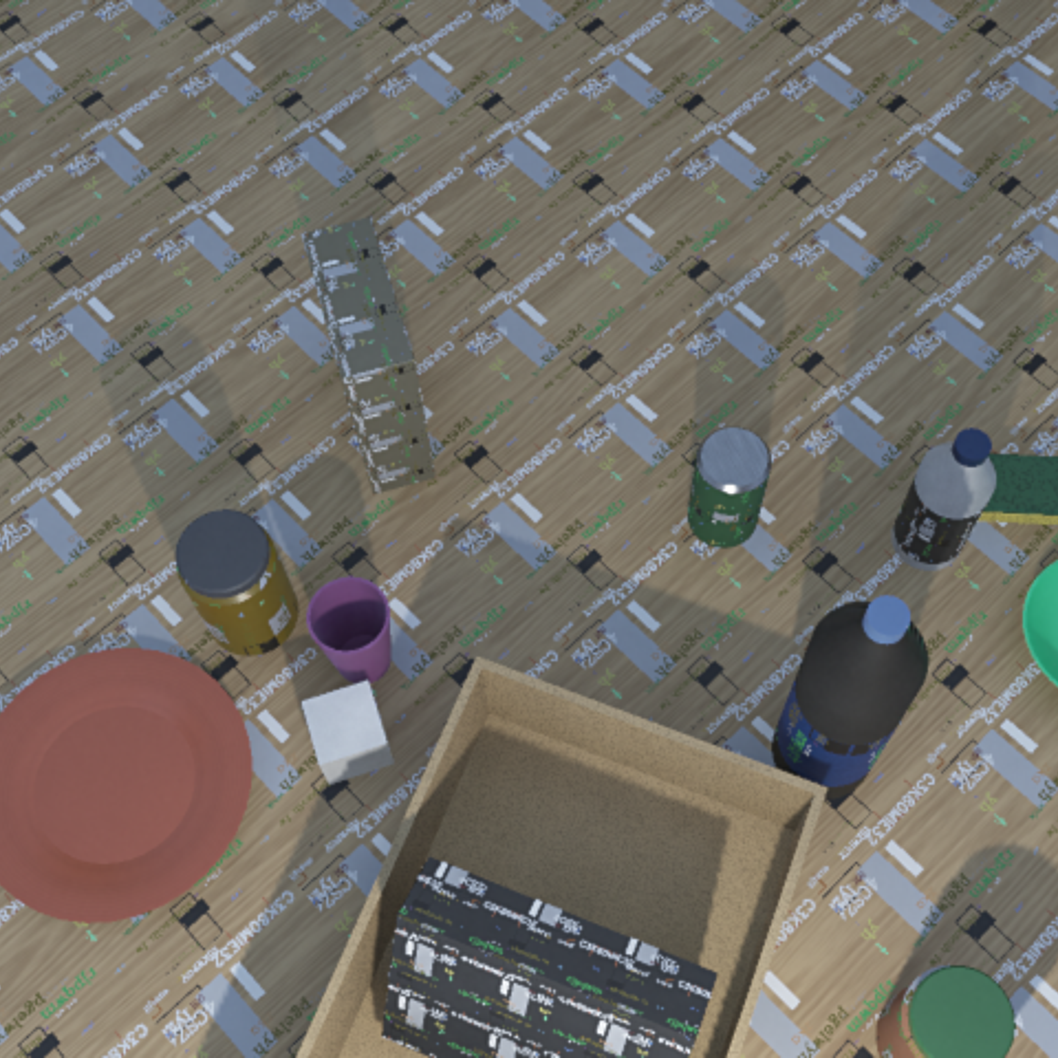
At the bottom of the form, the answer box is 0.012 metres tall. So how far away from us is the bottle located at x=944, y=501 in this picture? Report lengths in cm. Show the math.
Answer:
Real span ≈ 6.1 cm
Opposite edges: (914, 483), (980, 513)
Span in the image = √((980 − 914)² + (513 − 483)²) = 72 px
Focal length ≈ 1510 px
Depth = focal length × real span / span in the image = 1510 × 6.1 / 72 = 127.9 cm
